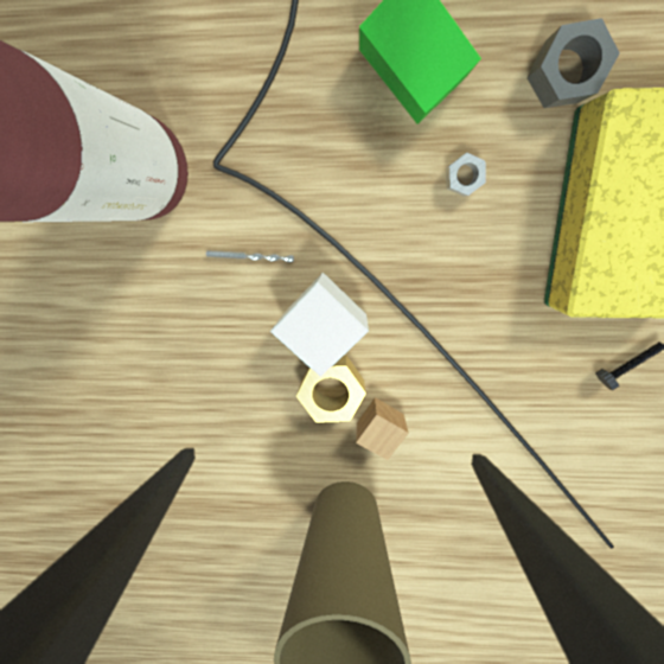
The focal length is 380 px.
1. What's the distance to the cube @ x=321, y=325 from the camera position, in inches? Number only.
8.3
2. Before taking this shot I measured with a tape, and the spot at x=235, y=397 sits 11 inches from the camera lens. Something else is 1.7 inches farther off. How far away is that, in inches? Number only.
12.7
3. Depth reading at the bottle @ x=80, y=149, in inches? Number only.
5.6
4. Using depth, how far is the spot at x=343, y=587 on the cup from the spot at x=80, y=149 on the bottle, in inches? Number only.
9.3
